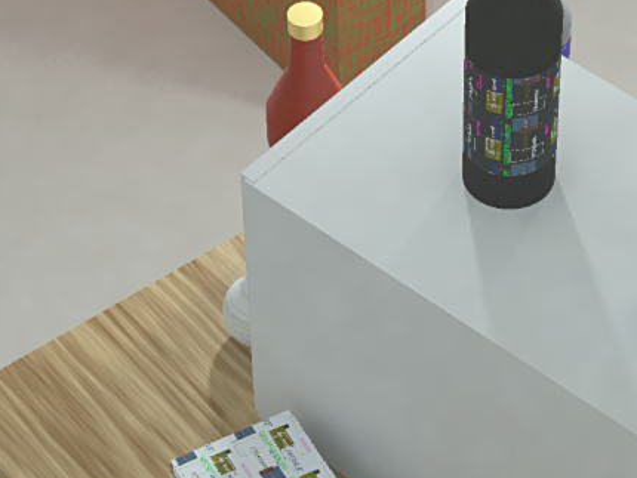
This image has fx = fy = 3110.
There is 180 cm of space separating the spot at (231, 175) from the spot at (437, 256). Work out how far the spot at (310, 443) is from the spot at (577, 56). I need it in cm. 183 centimetres
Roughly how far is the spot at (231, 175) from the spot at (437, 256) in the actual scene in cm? 180 centimetres
